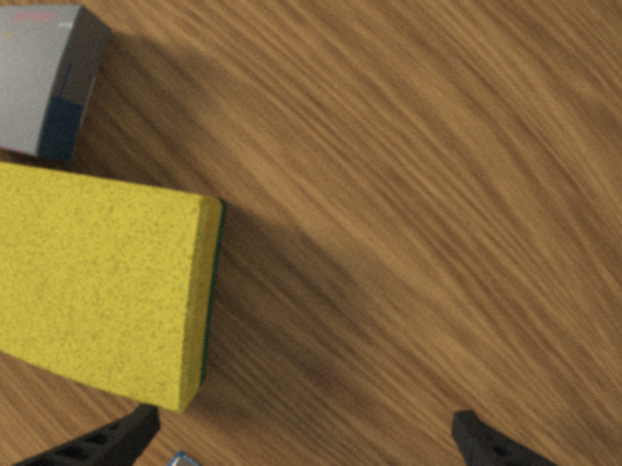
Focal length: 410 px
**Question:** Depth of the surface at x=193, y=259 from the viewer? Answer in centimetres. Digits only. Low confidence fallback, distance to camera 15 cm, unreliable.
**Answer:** 11.6

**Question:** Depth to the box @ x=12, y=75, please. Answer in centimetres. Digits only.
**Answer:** 11.5

